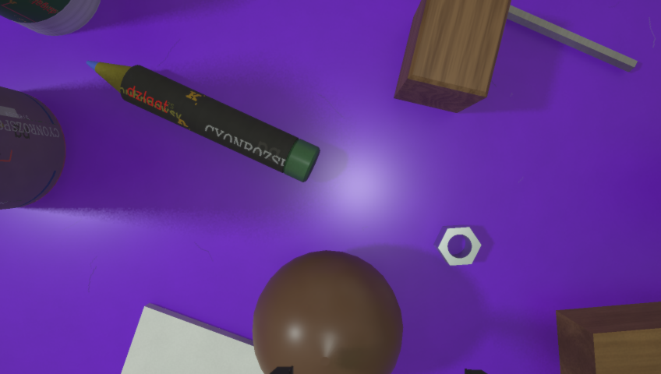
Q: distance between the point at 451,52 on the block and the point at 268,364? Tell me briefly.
approx 12.3 centimeters
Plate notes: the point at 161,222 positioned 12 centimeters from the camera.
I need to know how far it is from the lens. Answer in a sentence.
It's 12 centimeters, as stated.
